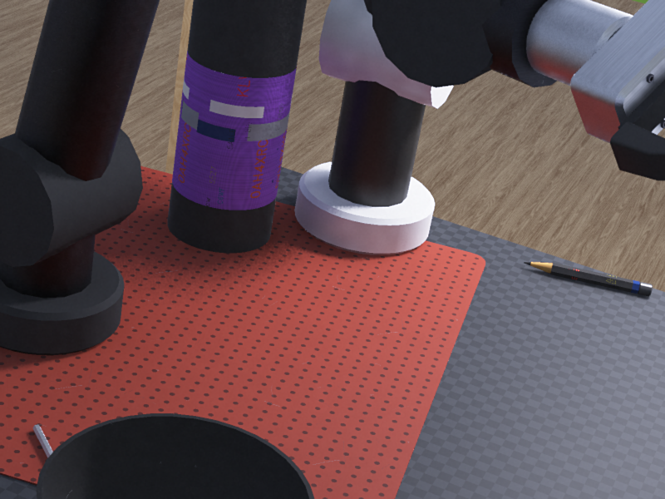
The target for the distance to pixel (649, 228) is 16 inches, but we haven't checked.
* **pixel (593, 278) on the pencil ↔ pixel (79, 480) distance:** 21.9 inches
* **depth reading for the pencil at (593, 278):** 48.6 inches
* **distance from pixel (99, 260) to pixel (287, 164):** 102.4 inches
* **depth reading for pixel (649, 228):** 144.1 inches
